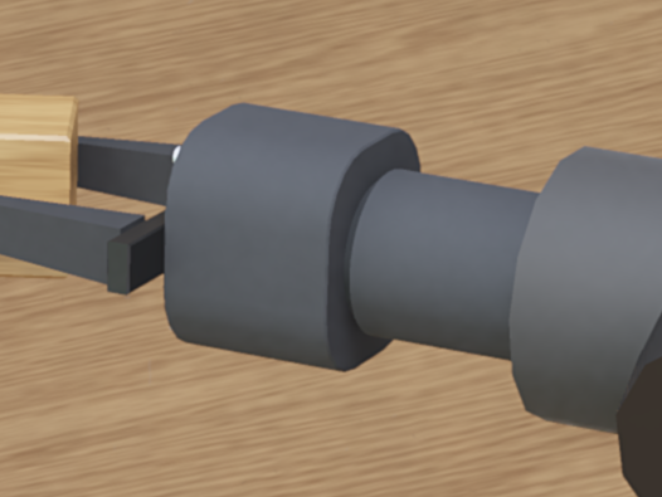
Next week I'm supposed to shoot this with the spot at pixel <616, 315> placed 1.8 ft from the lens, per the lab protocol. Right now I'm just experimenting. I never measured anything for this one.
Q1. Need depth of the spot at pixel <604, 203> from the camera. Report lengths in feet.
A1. The z-distance from the camera to the spot at pixel <604, 203> is 4.1 ft.

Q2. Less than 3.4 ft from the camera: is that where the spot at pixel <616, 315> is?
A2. no

